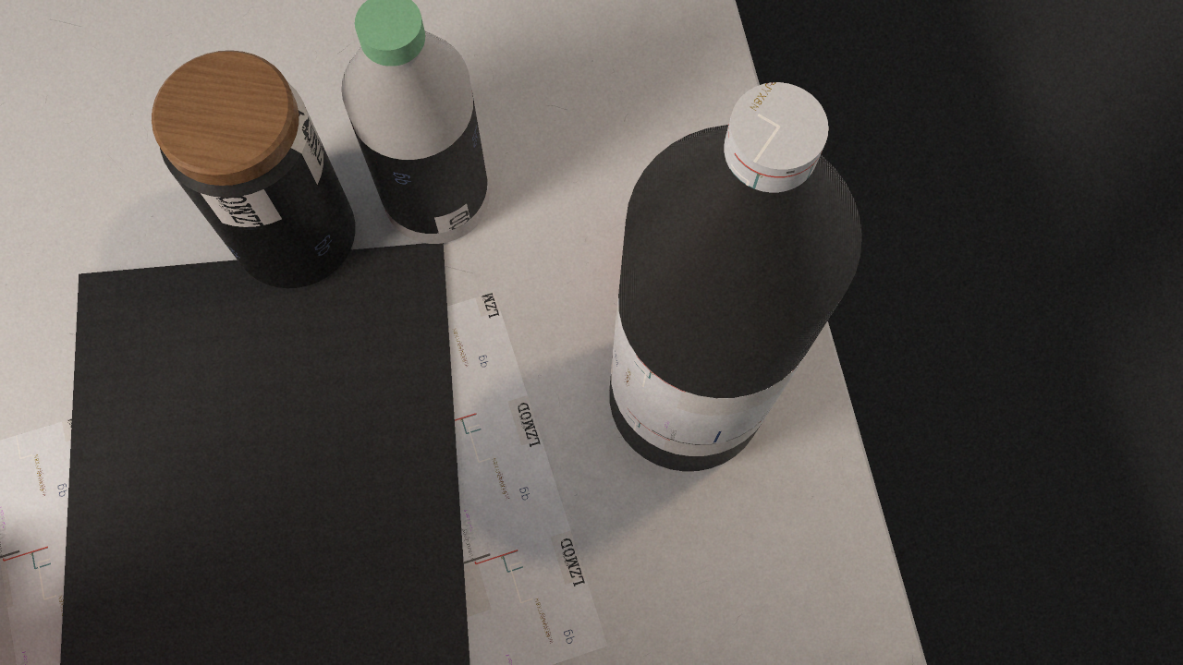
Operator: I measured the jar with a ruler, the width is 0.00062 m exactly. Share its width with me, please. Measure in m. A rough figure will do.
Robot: 0.00062 m can't be right. It looks like about 0.07 m.
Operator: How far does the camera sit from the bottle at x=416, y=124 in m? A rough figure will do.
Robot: ~0.54 m
